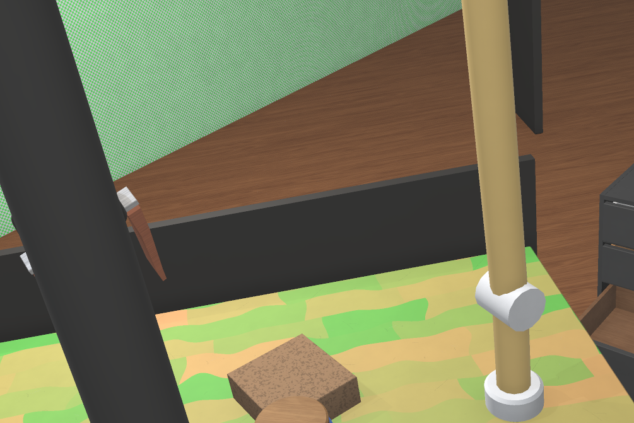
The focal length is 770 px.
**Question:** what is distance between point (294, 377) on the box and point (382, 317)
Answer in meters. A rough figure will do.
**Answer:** 0.21 metres

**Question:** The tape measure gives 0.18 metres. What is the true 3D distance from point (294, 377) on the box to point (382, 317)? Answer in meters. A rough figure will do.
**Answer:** 0.18 metres

